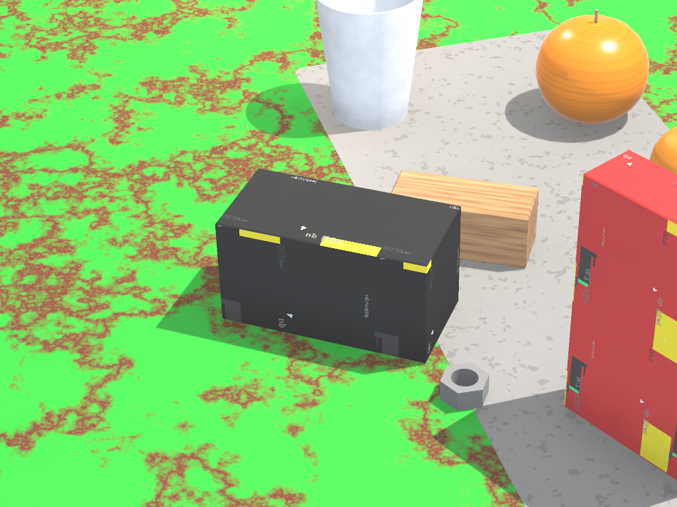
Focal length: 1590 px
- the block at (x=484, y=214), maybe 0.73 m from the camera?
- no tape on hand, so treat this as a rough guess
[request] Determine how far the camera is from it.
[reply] About 1.019 m.
